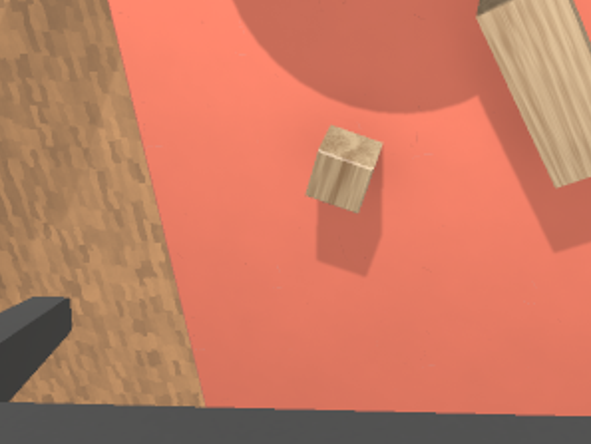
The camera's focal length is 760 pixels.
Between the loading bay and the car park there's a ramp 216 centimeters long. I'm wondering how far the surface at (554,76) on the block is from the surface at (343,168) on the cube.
13.3 centimeters
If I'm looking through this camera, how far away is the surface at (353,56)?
44.4 centimeters
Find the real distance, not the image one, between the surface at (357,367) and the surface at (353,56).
25.1 centimeters
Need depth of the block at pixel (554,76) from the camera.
38.4 centimeters
